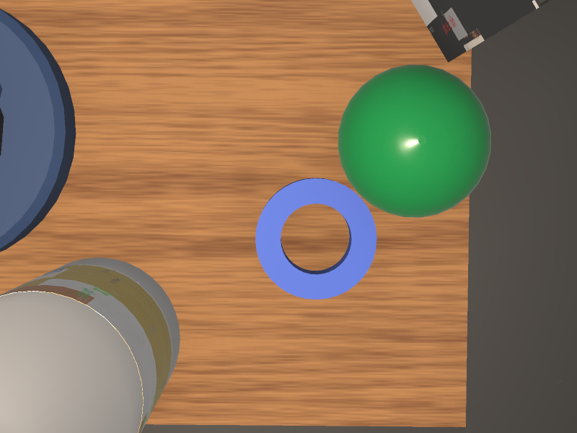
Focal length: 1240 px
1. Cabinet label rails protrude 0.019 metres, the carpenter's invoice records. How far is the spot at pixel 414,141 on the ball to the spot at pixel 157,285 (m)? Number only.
0.144
